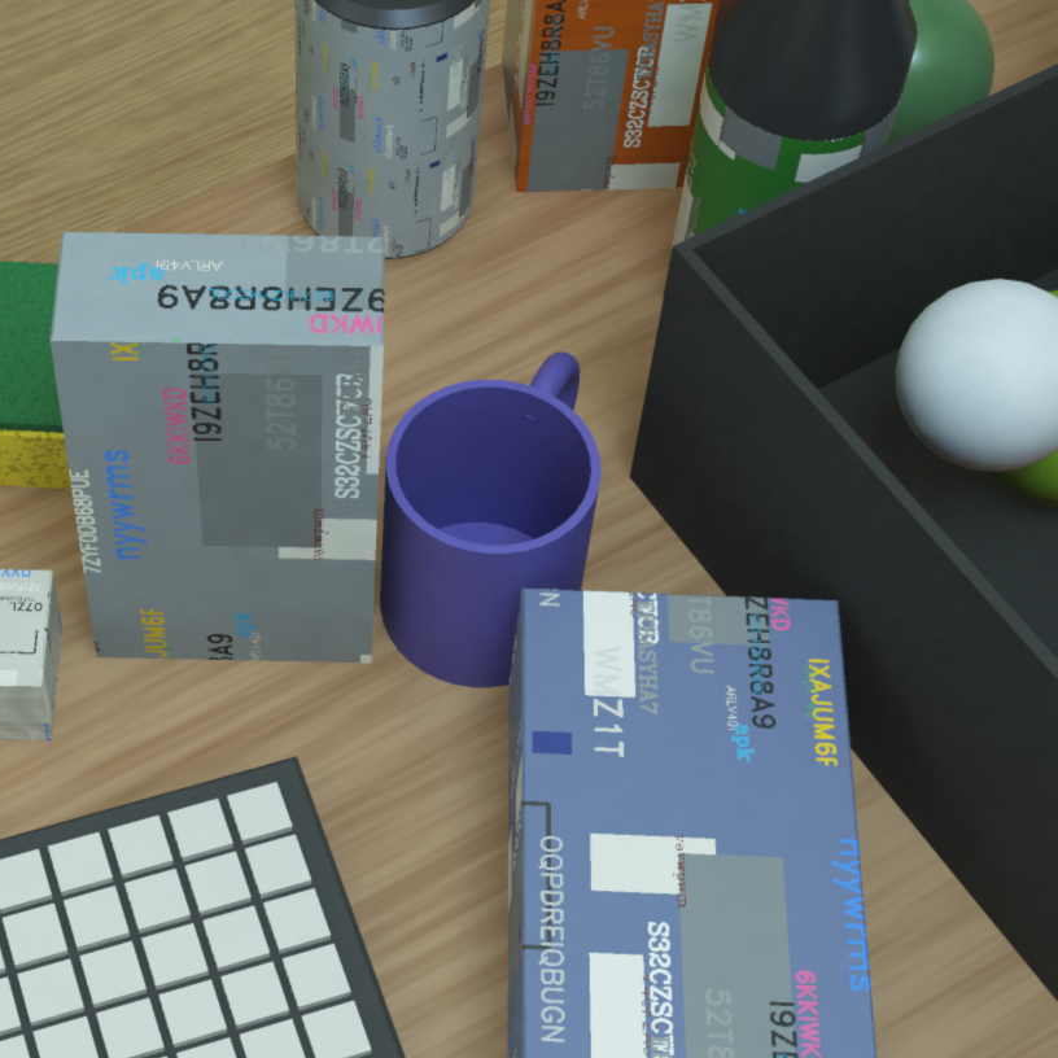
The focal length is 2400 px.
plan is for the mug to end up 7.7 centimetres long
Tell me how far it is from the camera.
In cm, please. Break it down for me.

True size ≈ 10.0 cm
Opposite edges: (483, 685), (497, 380)
Size in pixels = √((497 - 483)² + (685 - 380)²) = 305 px
Depth = focal length × true size / size in pixels = 2400 × 10.0 / 305 = 78.7 cm
